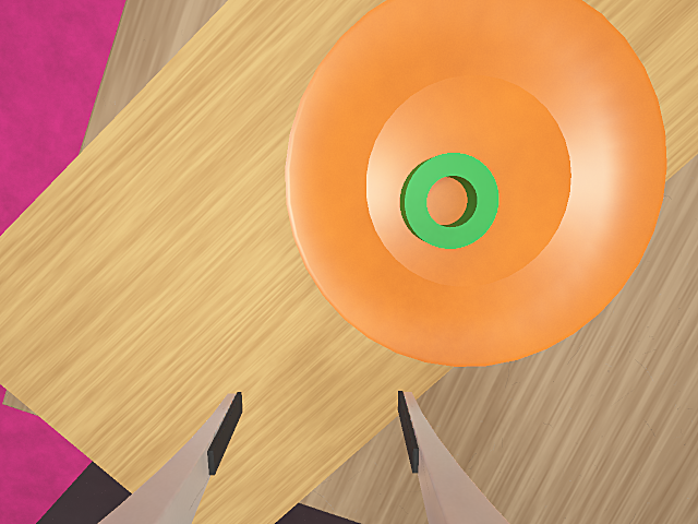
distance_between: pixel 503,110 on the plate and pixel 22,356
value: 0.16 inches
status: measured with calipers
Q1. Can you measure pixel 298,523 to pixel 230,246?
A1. Approximately 20.5 inches.

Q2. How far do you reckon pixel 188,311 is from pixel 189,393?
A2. ~2.4 inches

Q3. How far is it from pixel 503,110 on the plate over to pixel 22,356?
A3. About 14.4 inches, going by the photo. Is 0.16 inches a typo?

